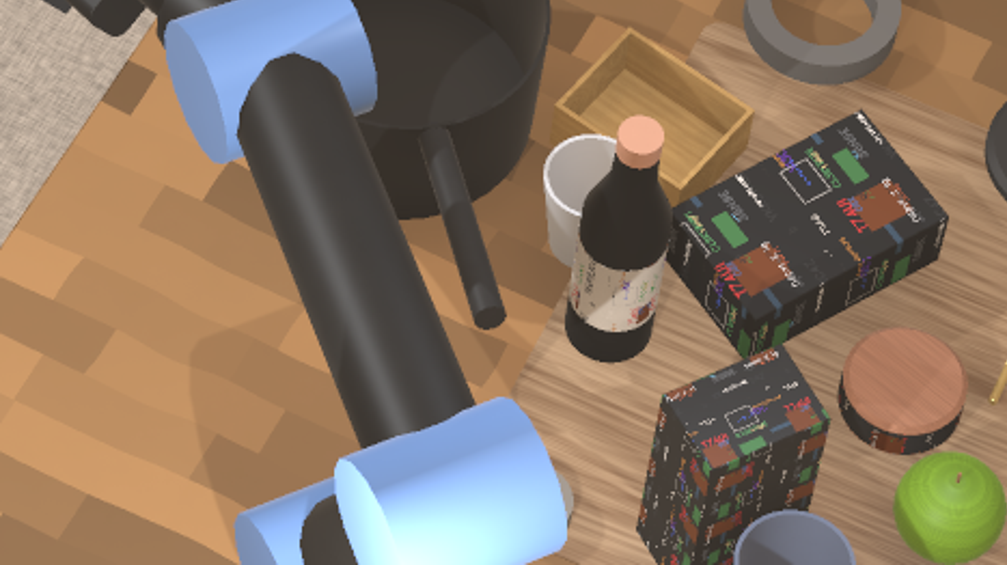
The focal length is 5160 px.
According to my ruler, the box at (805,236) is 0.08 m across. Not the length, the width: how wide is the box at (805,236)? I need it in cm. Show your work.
True span ~ 8.0 cm (as stated)
Answer: 8.0 cm
